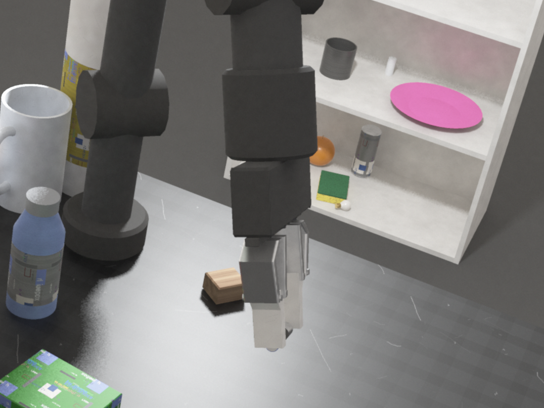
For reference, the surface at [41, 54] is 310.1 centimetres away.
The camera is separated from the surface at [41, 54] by 310.1 centimetres.
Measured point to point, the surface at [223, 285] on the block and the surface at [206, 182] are 167.9 centimetres apart.
